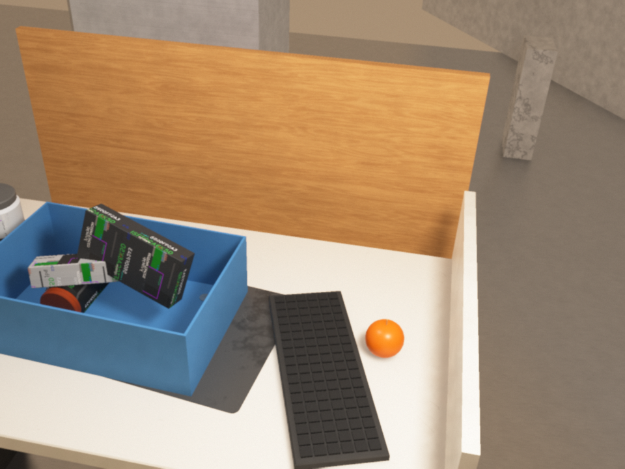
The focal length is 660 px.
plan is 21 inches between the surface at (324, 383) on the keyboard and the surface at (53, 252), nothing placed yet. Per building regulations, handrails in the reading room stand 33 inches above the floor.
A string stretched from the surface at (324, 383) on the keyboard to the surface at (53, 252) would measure 23 inches.
